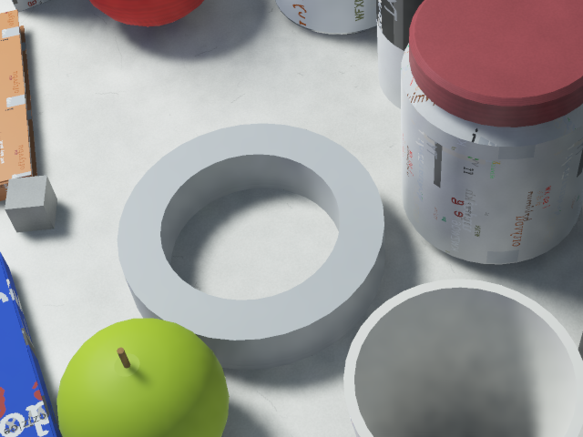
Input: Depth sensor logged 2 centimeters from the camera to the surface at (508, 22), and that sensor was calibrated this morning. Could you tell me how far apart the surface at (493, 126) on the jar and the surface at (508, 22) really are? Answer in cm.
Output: ~4.2 centimeters
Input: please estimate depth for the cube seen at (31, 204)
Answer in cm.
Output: ~45.3 centimeters
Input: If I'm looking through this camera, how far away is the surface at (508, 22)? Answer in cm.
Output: Roughly 37.6 centimeters. The 2 centimeters figure must have the wrong number or unit.
